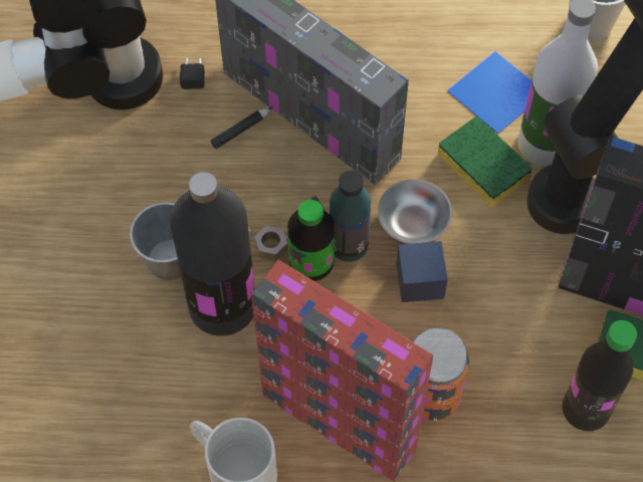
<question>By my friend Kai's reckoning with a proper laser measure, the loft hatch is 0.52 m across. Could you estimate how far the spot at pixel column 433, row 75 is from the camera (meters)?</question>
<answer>1.9</answer>
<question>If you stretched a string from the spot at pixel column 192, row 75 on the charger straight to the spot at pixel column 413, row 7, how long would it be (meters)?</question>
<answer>0.34</answer>
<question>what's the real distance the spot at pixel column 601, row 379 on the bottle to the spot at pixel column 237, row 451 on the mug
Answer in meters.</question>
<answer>0.45</answer>
